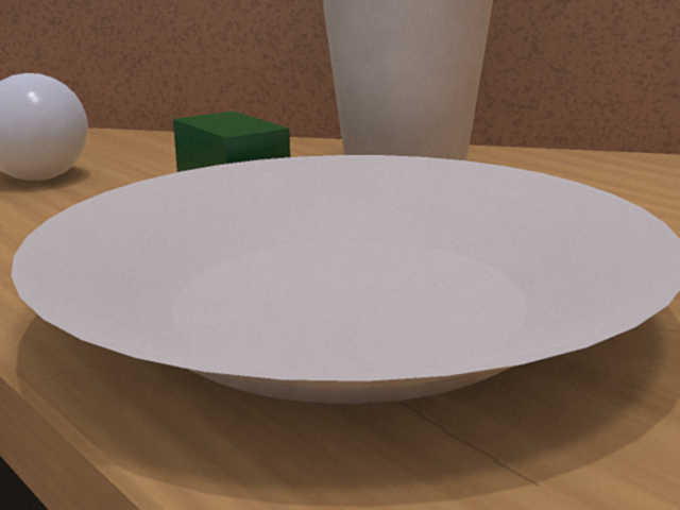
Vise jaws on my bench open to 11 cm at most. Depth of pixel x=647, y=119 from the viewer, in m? approximately 0.391 metres
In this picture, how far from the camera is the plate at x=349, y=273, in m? approximately 0.249 metres
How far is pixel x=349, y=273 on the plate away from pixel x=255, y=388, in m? approximately 0.072 metres
